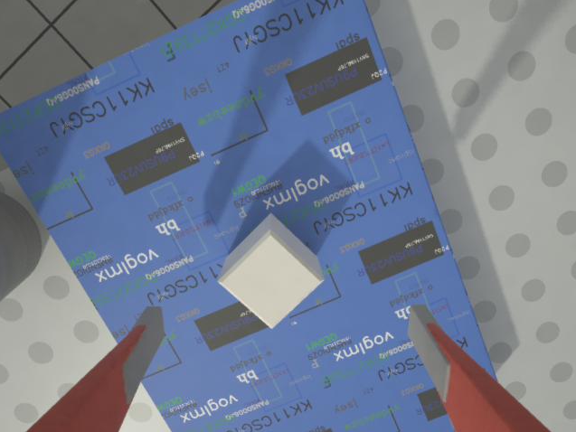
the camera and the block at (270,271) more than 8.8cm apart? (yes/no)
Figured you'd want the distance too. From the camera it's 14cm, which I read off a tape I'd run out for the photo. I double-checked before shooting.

Yes

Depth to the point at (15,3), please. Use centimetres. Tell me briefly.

The camera is 16.6cm from the point at (15,3).

